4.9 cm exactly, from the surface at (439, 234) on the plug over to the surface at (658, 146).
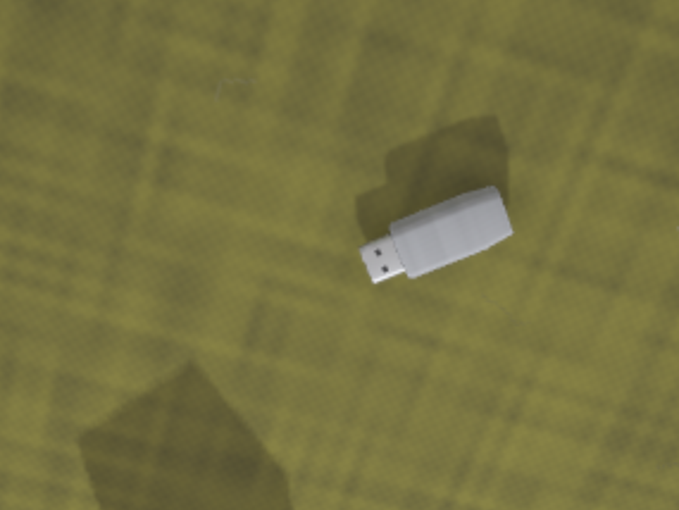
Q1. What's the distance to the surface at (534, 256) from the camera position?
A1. 19.5 cm

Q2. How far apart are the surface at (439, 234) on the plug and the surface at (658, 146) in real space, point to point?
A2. 4.9 cm

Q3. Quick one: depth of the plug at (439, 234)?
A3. 18.5 cm

